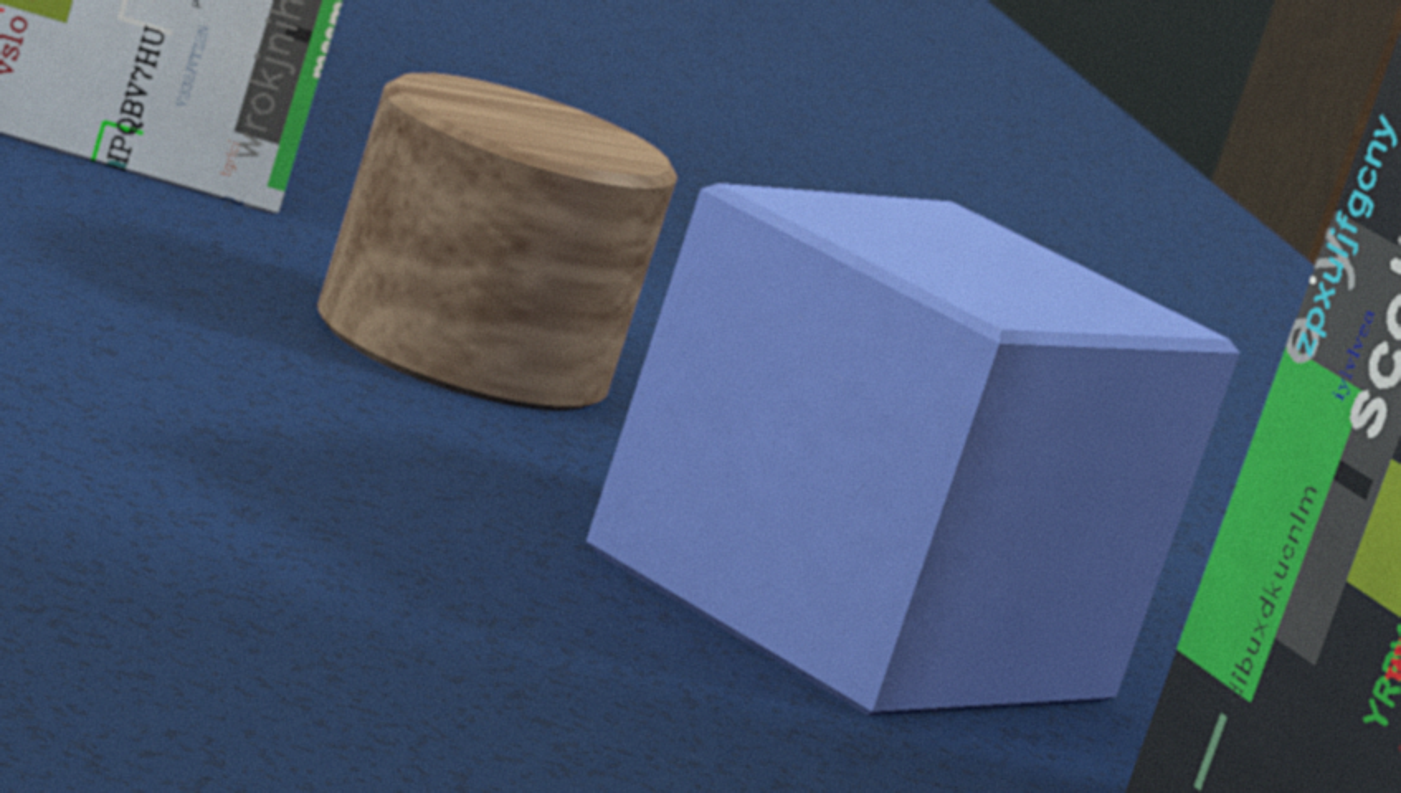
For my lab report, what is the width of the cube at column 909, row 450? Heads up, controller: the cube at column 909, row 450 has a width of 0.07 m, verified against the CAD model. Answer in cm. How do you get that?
Actual size ≈ 7.0 cm (your figure)
No estimate is needed, so the answer is 7.0 cm.
